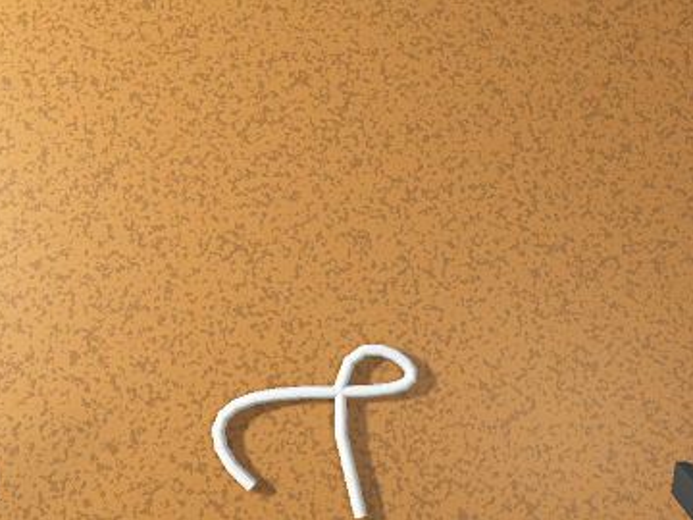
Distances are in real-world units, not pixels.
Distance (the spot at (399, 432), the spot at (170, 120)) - 18.3 cm.
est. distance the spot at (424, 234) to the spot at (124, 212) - 14.3 cm.
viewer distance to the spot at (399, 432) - 31.3 cm.
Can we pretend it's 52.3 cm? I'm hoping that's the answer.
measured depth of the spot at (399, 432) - 31.3 cm.
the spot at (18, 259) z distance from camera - 31.4 cm.
